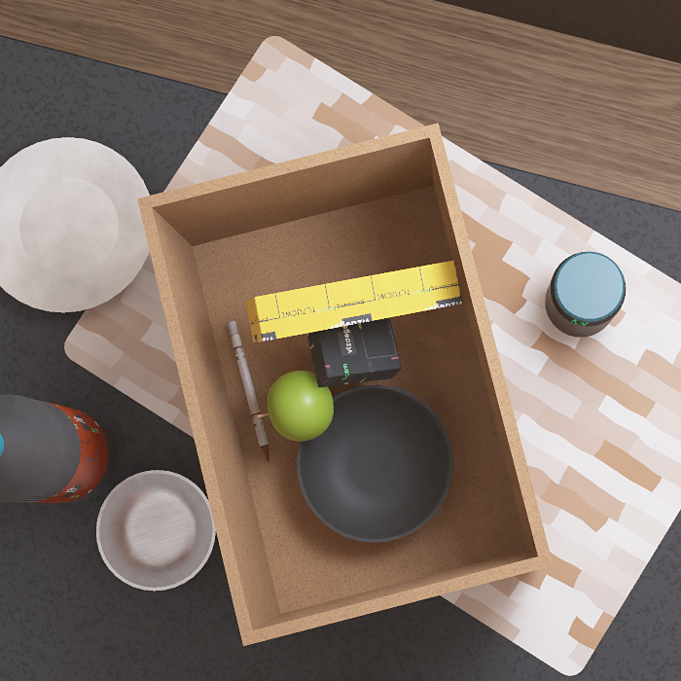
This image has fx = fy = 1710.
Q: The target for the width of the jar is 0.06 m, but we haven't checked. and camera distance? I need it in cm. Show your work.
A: True size ≈ 6.6 cm
Edges: (551, 277), (618, 311)
Apparent size = √((618 − 551)² + (311 − 277)²) = 75 px
Depth = focal length × true size / apparent size = 1710 × 6.6 / 75 = 150.5 cm
